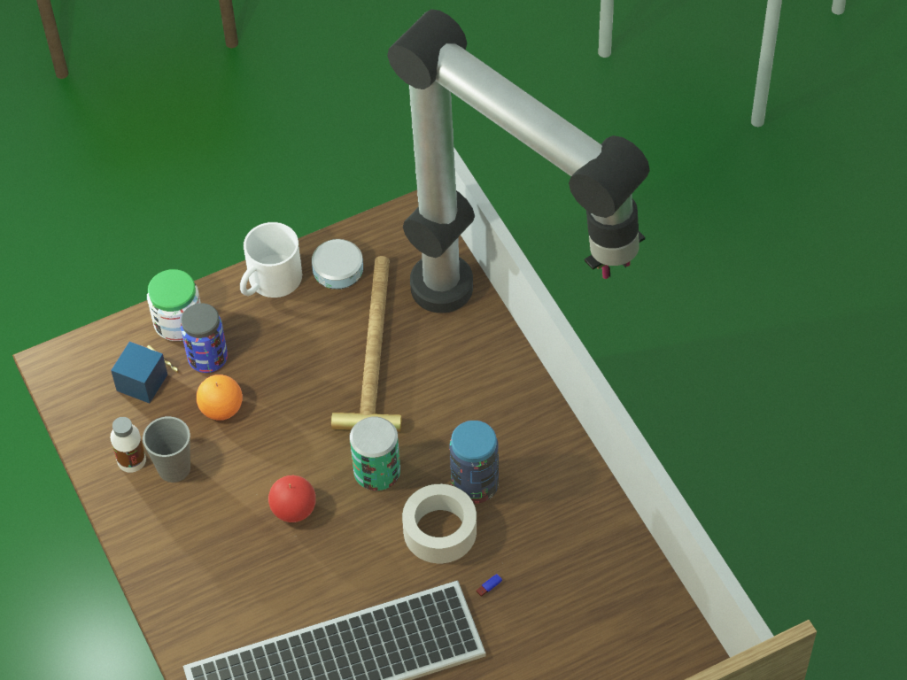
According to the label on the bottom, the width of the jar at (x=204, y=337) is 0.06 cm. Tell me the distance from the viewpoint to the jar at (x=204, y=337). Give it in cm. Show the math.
0.06 cm can't be right, so I'll go by the picture.
Actual size ≈ 6.4 cm
Endpoints: (184, 342), (223, 333)
Apparent size = sqrt((223 - 184)^2 + (342 - 333)^2) = 40 px
Focal length ≈ 2190 px
Distance = focal length * actual size / apparent size = 2190 * 6.4 / 40 = 350.4 cm
